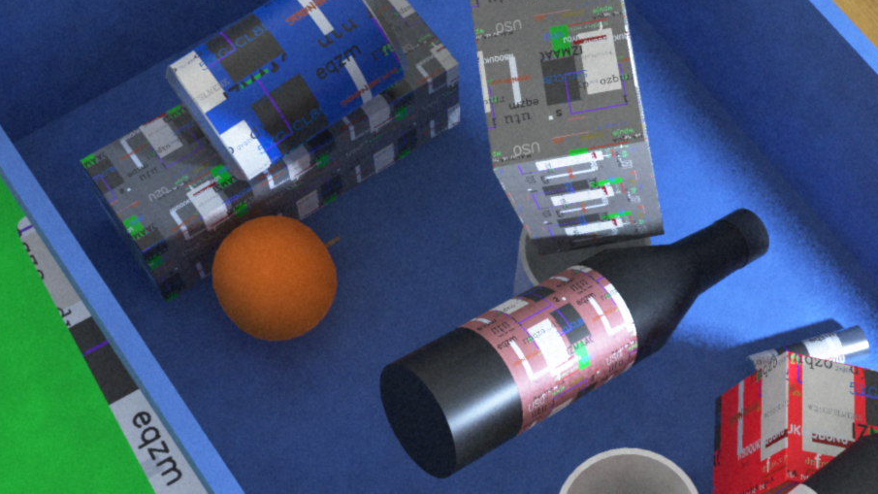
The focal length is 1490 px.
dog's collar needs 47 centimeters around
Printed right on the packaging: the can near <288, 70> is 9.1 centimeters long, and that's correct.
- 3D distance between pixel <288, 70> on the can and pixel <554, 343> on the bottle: 16.7 centimeters
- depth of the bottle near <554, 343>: 59.6 centimeters
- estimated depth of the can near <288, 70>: 64.1 centimeters
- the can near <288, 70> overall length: 9.1 centimeters
